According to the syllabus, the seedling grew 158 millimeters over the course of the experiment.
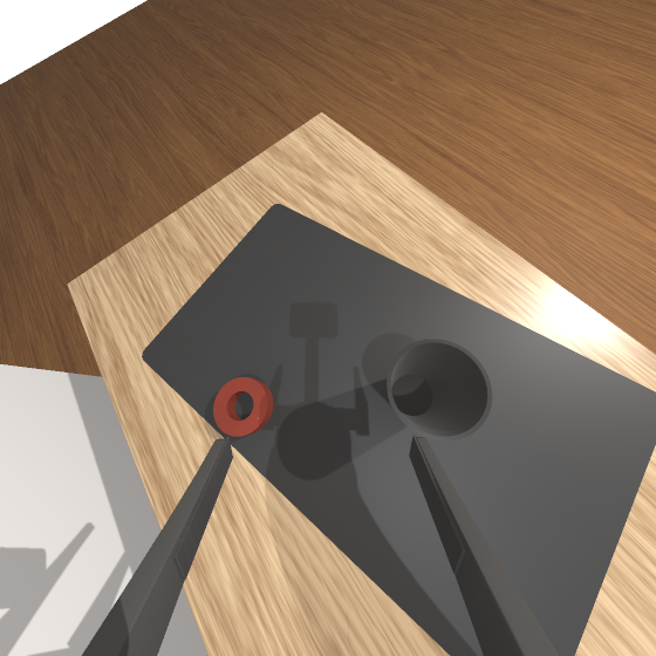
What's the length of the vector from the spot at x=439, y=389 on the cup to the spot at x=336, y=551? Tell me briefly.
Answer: My estimate is 187 millimeters.
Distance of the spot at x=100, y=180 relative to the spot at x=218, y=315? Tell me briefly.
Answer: I get 2236 millimeters.
